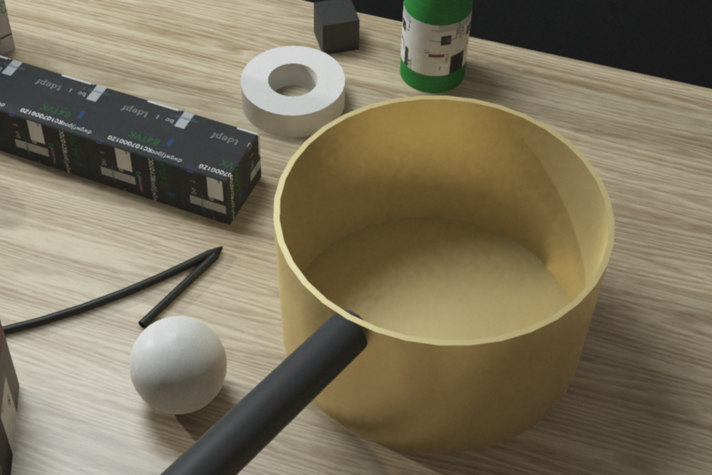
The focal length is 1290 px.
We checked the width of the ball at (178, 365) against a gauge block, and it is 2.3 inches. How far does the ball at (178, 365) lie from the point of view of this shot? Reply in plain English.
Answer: The depth is 30.2 inches.
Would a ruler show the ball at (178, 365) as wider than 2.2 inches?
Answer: yes
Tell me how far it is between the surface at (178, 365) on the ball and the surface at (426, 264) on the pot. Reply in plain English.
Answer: It comes to 8 inches.
